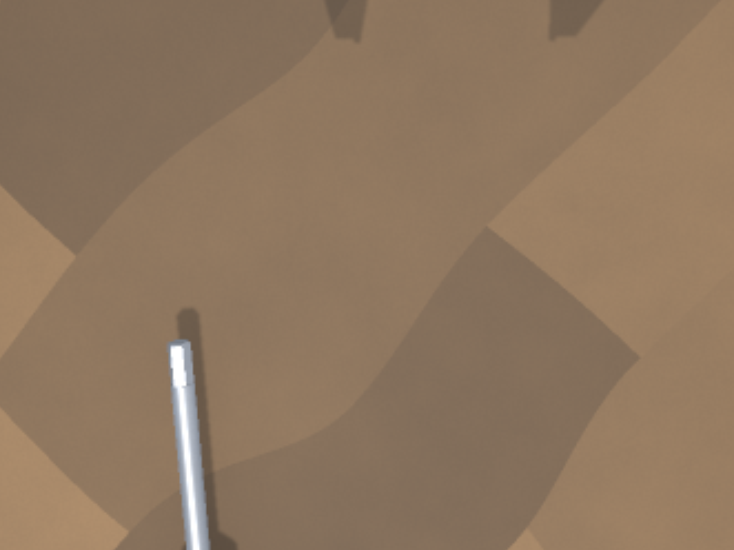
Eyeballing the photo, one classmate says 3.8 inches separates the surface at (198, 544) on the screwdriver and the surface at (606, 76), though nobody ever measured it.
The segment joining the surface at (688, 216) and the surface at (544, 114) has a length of 1.7 inches.
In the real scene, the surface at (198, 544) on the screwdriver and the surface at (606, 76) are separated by 5.8 inches, point to point.
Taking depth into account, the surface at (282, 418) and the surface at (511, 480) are 2.3 inches apart.
